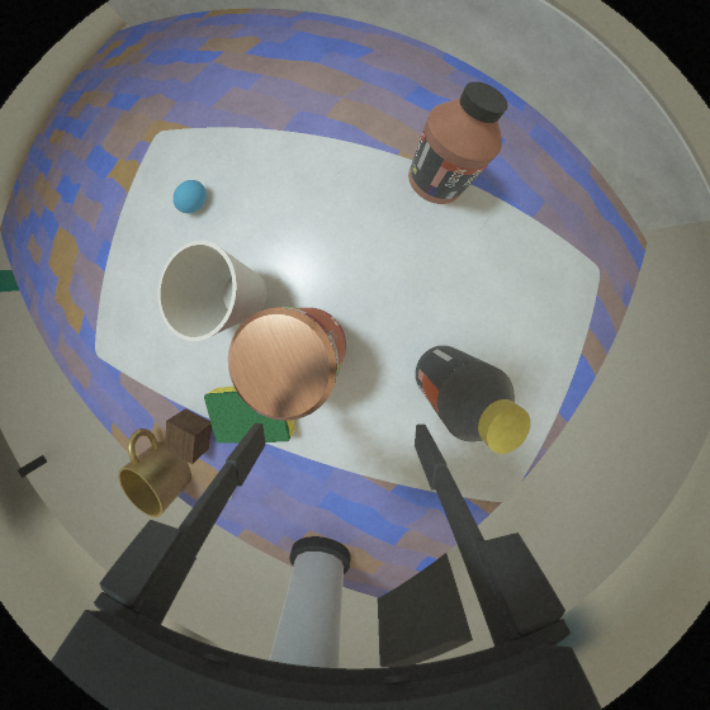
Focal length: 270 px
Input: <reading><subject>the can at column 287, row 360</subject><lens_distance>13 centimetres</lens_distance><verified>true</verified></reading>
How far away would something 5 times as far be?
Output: 65 centimetres
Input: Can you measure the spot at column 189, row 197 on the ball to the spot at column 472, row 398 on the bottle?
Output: about 25.8 centimetres
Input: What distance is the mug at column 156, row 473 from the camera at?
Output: about 19.9 centimetres
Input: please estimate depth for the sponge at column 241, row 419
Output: about 20.7 centimetres
